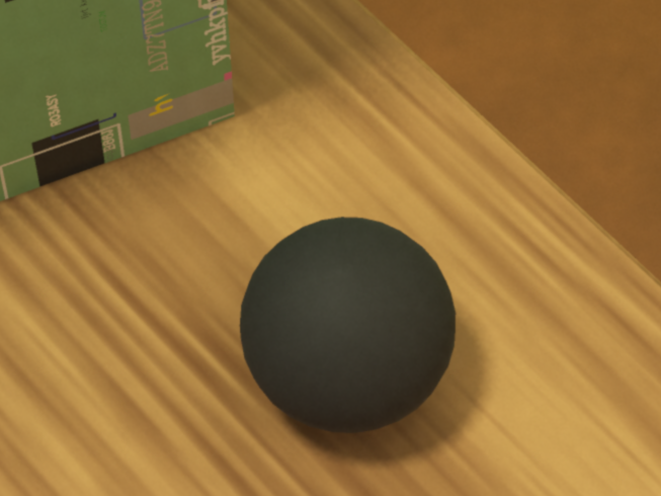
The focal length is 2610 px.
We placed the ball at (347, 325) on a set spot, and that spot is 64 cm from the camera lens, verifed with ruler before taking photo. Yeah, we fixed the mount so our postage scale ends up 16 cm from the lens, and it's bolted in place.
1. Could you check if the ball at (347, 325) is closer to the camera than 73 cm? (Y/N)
Y
